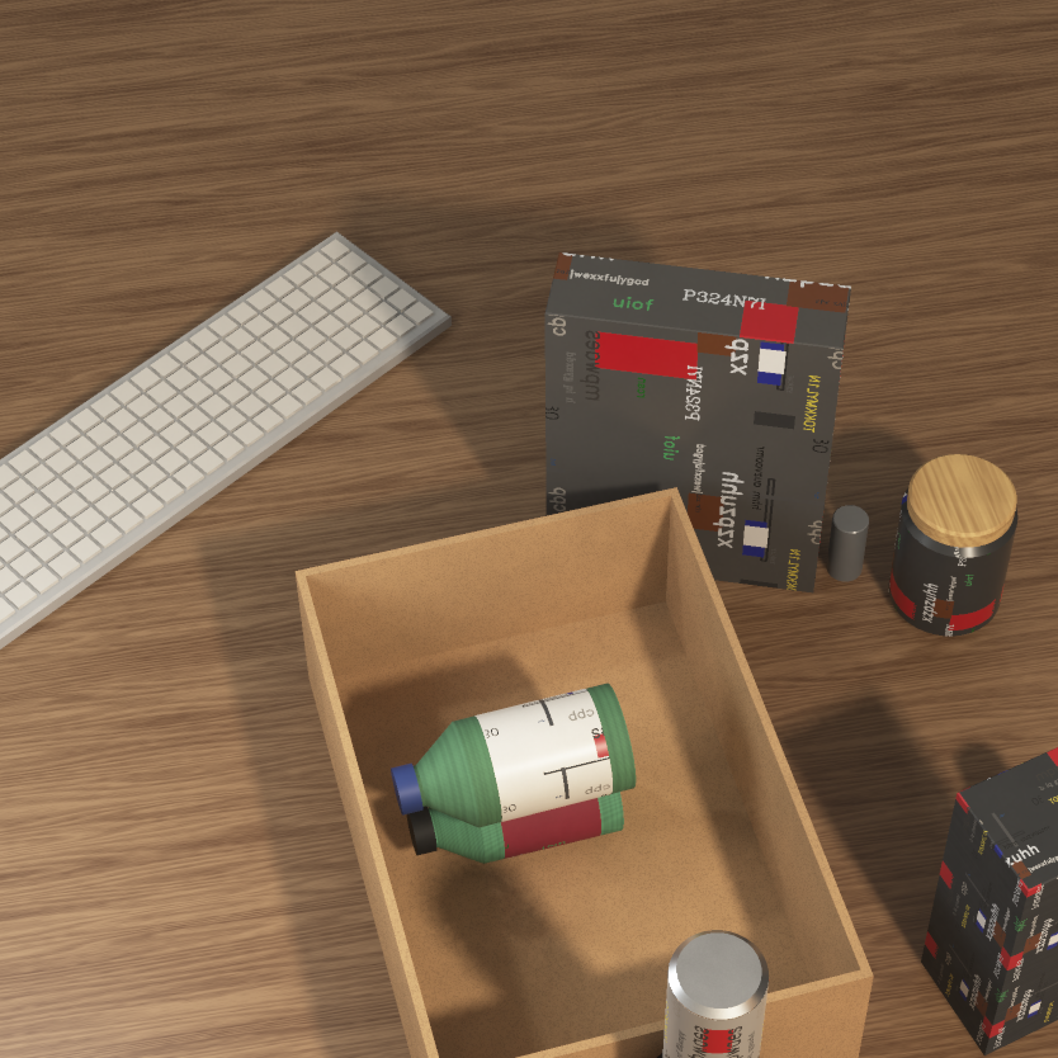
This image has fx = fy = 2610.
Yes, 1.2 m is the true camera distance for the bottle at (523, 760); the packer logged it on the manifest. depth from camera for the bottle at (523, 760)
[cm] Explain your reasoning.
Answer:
Depth ≈ 120.0 cm (your figure)
No estimate is needed, so the answer is 120.0 cm.
